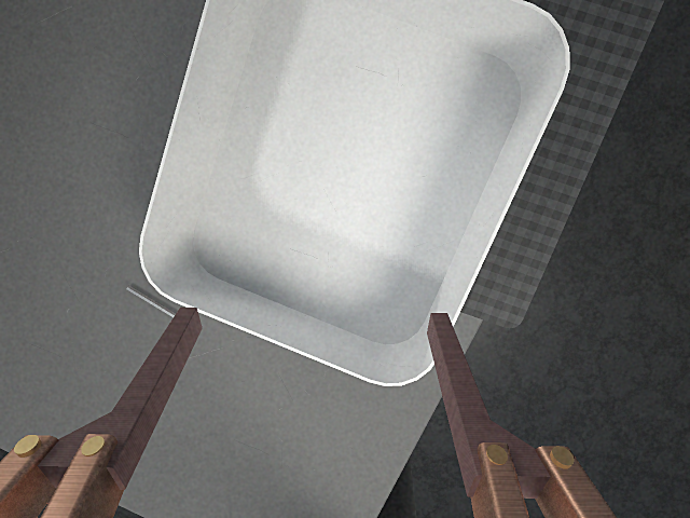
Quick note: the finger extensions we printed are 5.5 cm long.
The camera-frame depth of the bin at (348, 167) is 33.2 cm.
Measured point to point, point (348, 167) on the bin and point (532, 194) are 16.3 cm apart.
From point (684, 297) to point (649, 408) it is 35.5 cm.
